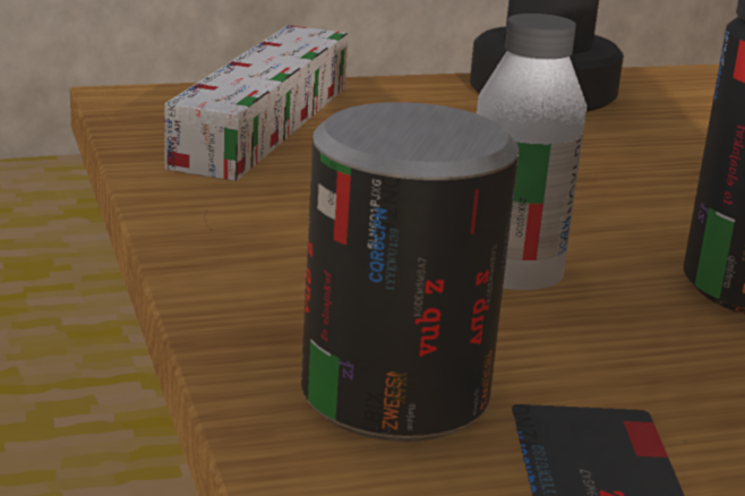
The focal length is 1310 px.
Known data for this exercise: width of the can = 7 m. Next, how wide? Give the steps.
7 m can't be right, so I'll go by the picture.
Distance ≈ 47.8 cm
Edge pixels: (307, 265), (502, 278)
Apparent span = √((502 − 307)² + (278 − 265)²) = 195 px
True span = distance × apparent span ÷ focal length = 47.8 × 195 ÷ 1310 = 7.1 cm
